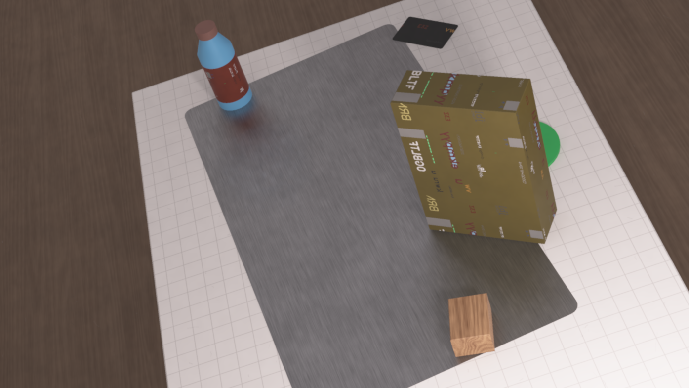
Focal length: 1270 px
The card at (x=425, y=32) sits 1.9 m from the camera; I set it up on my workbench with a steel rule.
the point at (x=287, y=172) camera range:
1.77 m
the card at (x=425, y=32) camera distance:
1.9 m
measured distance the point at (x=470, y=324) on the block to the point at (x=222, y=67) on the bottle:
0.6 m
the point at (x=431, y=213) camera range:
1.6 m
